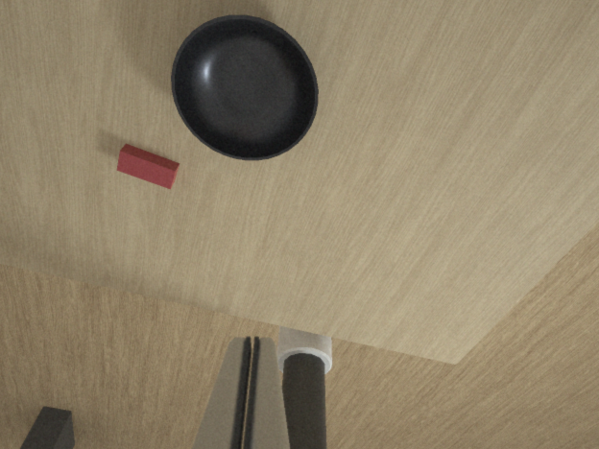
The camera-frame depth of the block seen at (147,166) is 42.6 centimeters.
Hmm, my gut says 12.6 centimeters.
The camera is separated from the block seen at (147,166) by 42.6 centimeters.
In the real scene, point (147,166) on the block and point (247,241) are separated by 15.1 centimeters, point to point.
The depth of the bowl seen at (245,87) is 38.3 centimeters.
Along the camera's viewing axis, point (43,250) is 53.3 centimeters out.
